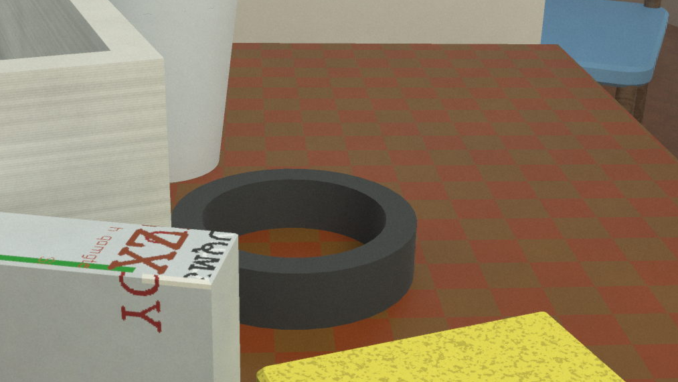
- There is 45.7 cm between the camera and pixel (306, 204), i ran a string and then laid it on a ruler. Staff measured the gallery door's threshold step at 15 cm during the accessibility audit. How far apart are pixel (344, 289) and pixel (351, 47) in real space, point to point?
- approximately 39 cm
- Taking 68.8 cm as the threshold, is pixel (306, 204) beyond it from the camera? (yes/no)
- no
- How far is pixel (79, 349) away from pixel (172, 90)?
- approximately 24.4 cm
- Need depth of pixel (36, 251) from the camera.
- approximately 25.1 cm
